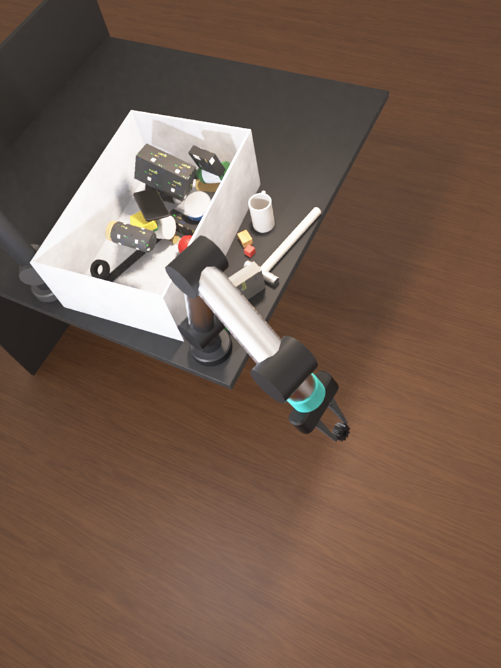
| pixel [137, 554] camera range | 2.224 meters |
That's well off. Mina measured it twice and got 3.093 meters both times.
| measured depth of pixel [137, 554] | 3.093 meters |
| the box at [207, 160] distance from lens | 2.307 meters |
